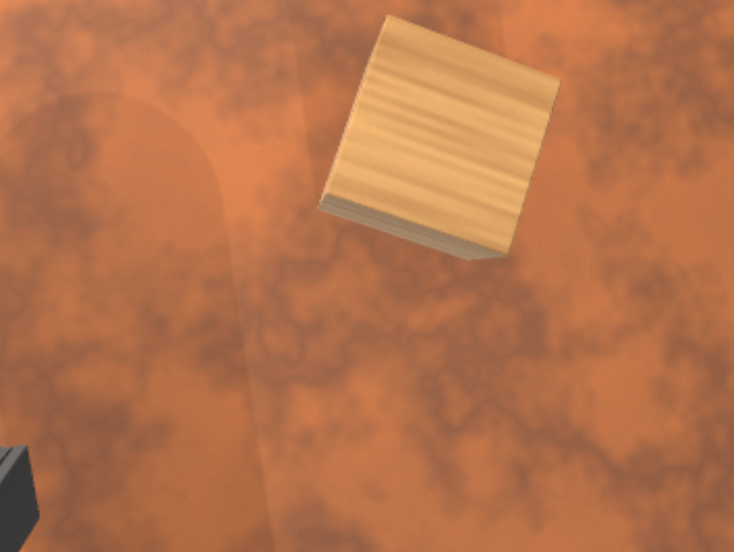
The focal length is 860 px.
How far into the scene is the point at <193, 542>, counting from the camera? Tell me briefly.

26.7 cm or so.

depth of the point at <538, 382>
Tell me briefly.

Estimated at 27.7 cm.

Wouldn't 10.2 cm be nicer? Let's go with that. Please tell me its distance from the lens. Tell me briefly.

The camera is 27.7 cm from the point at <538, 382>.

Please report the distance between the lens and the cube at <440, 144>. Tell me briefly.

Estimated at 22.3 cm.

